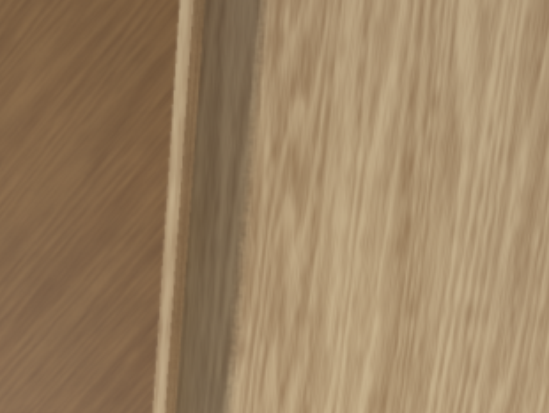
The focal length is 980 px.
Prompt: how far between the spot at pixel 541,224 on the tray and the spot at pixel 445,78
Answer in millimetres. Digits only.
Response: 54

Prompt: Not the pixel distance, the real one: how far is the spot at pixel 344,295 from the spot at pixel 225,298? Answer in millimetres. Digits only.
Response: 37

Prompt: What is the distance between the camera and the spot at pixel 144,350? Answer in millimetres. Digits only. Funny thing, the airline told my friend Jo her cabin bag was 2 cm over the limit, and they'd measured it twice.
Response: 316

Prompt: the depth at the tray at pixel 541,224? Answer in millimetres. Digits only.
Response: 299

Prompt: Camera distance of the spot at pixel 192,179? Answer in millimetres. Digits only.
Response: 300

